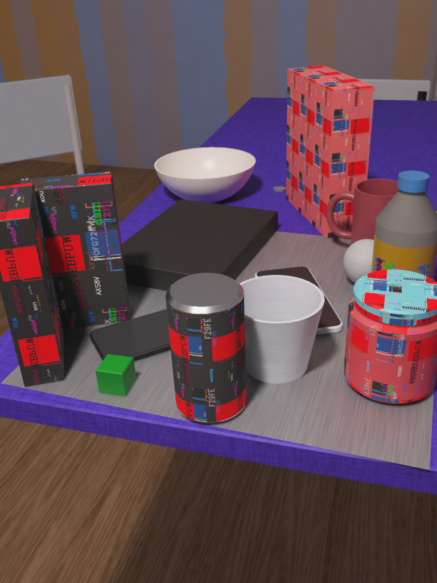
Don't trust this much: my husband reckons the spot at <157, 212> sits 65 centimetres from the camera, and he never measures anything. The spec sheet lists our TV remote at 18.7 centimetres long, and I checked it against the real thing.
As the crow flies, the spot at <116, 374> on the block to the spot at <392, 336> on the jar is 25.3 centimetres.
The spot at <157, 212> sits 98.8 centimetres from the camera.
